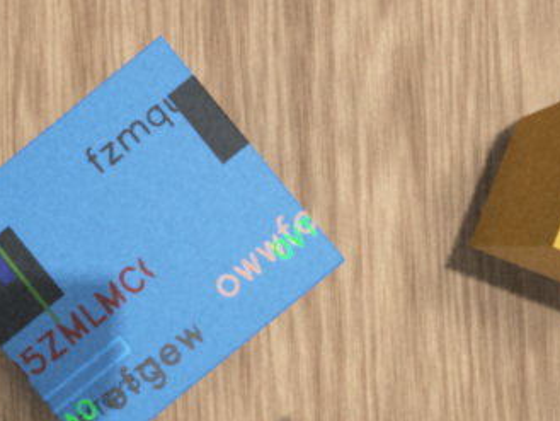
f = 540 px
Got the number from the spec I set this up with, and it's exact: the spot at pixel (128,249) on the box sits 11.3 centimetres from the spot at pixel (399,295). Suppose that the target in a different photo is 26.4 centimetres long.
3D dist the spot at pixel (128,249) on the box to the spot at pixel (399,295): 11.3 centimetres
